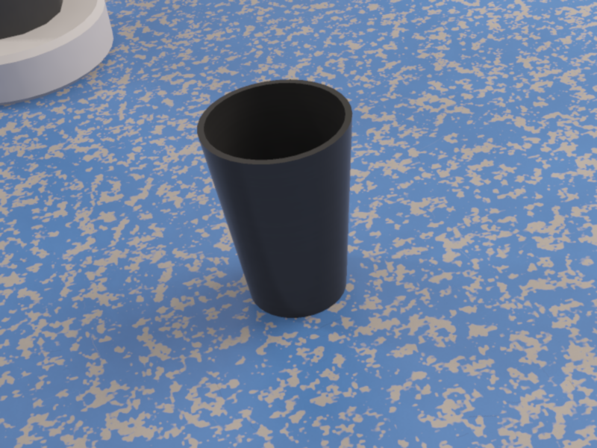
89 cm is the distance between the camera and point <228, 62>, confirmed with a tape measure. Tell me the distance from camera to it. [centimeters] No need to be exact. 89 cm.
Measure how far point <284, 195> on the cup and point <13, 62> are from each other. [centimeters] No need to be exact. 39 cm.
